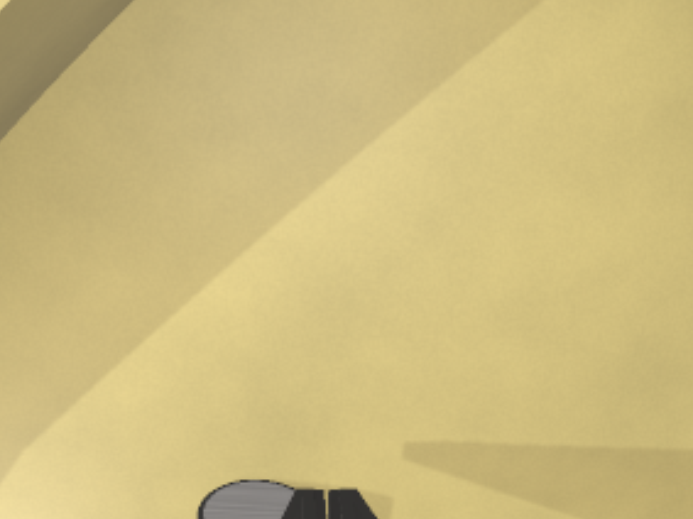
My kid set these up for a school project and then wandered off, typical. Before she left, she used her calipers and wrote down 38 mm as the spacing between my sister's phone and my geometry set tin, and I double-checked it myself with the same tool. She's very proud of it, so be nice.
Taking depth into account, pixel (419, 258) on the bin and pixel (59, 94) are 77 mm apart.
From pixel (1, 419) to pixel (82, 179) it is 60 mm.
